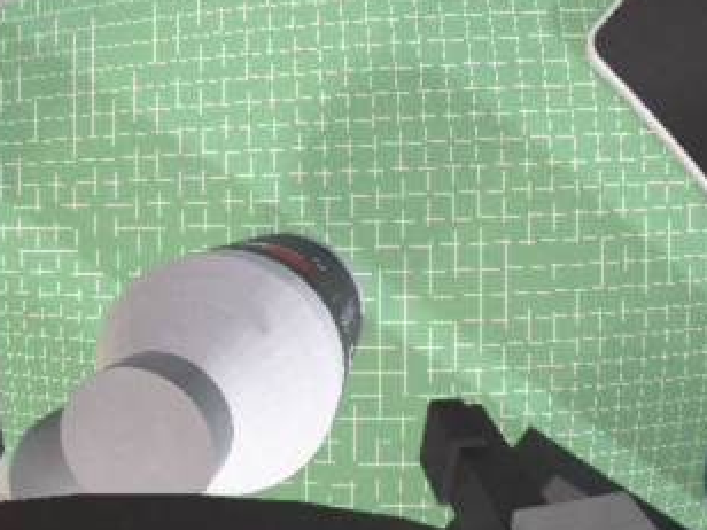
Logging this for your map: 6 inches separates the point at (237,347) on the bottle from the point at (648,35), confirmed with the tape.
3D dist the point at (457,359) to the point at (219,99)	4 inches.
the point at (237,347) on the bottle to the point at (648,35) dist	6 inches.
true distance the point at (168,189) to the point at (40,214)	2 inches.
